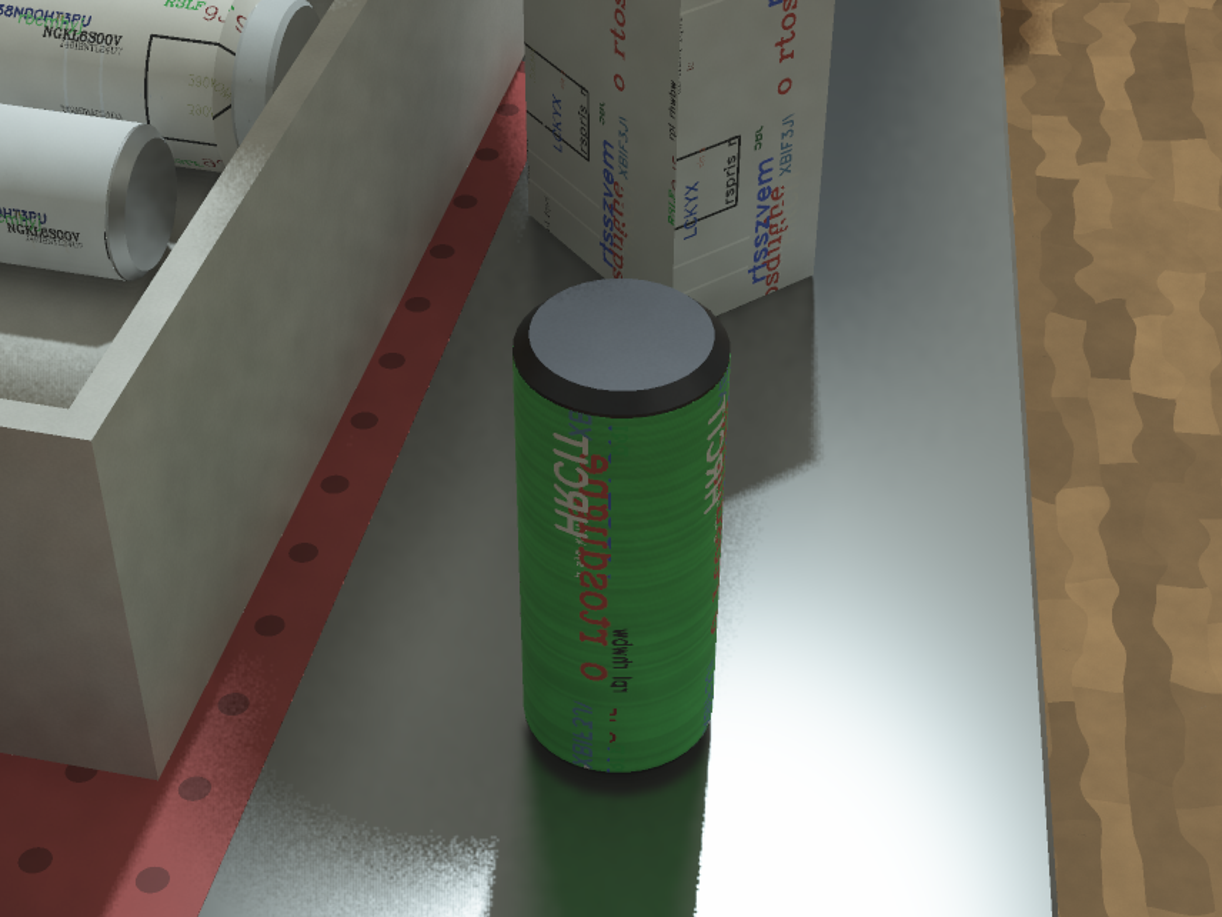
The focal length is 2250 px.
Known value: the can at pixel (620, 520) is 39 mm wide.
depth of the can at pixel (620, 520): 419 mm
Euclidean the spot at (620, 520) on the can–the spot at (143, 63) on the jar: 249 mm
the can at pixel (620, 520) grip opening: 39 mm
